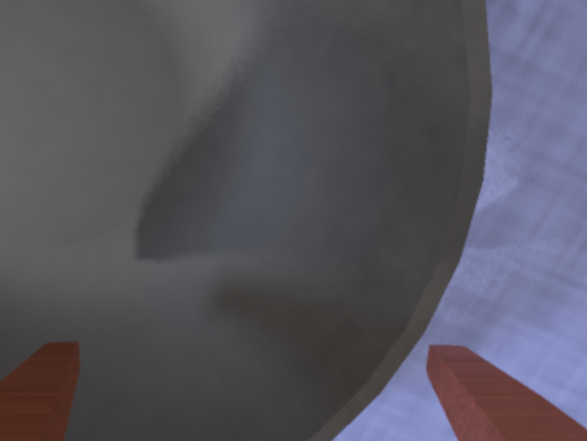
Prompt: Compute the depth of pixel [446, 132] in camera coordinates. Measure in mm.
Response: 101

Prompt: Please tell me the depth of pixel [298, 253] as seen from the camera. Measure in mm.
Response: 125

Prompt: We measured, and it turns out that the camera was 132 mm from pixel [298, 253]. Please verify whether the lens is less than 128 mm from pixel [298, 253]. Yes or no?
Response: no

